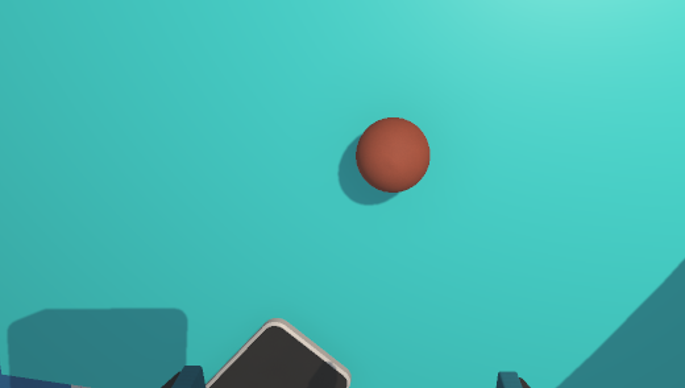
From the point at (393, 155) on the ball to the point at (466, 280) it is 10.7 centimetres.
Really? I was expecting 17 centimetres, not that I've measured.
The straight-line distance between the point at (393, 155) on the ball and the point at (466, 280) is 10.7 centimetres.
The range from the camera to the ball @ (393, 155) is 23.2 centimetres.
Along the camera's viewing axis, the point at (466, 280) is 28.7 centimetres out.
